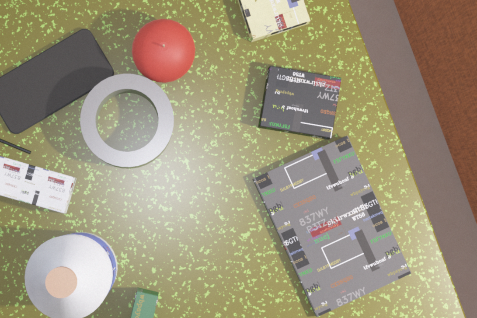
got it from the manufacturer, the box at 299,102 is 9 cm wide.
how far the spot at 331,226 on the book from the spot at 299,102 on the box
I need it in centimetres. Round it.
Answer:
16 cm
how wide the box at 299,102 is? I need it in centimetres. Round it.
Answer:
9 cm
